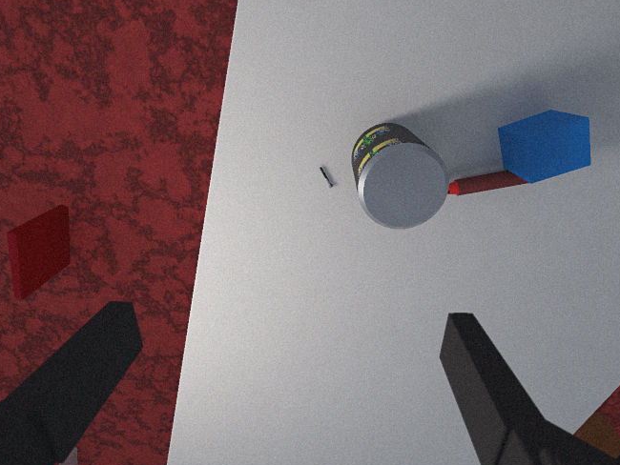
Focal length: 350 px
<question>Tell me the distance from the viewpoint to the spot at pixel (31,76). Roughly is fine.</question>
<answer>1.27 m</answer>
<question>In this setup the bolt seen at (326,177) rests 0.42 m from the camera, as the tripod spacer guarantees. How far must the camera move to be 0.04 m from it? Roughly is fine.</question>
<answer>0.38 m</answer>
